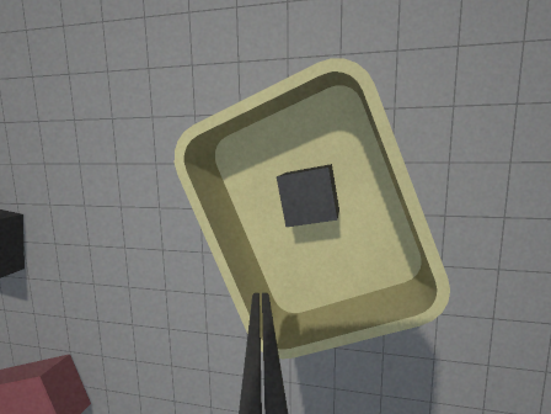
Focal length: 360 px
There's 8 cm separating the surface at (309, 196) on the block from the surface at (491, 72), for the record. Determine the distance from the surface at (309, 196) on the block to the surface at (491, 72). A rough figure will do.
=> 8 cm
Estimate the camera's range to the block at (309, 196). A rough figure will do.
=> 13 cm
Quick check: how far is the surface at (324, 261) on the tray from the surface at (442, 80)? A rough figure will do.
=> 8 cm
